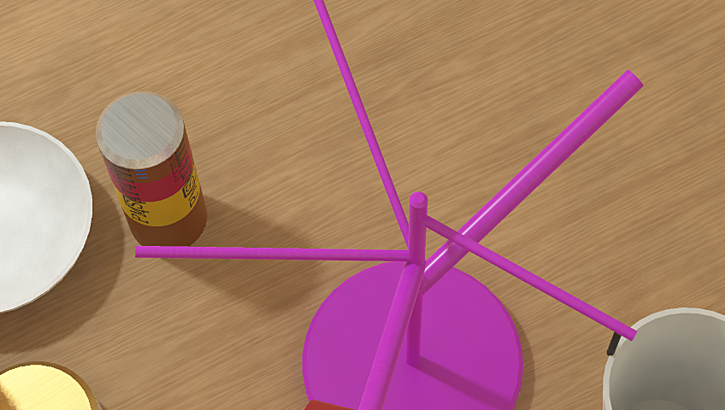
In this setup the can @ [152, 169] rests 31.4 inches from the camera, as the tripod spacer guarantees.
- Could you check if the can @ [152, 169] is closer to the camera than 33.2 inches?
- Yep.
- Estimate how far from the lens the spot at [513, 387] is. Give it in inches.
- 33.3 inches.
